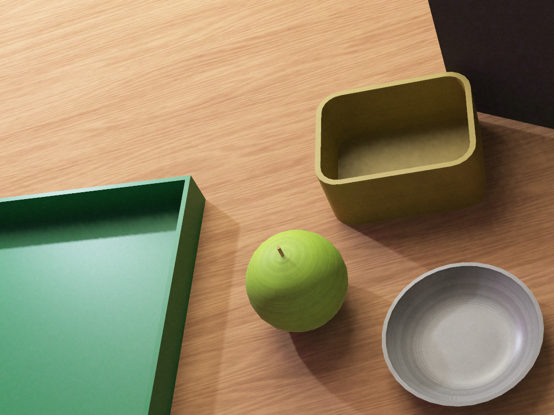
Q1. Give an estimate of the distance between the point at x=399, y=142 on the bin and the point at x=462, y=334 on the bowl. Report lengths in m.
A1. 0.194

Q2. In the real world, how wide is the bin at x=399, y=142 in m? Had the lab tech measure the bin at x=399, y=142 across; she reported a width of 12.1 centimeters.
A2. 0.121

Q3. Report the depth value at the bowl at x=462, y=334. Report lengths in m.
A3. 0.679

